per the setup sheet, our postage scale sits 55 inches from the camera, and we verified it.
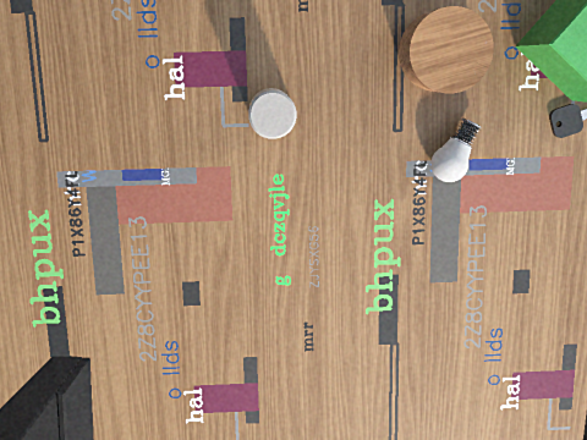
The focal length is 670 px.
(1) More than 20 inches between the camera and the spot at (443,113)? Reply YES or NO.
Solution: NO
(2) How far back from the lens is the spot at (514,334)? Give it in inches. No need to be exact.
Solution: about 18 inches
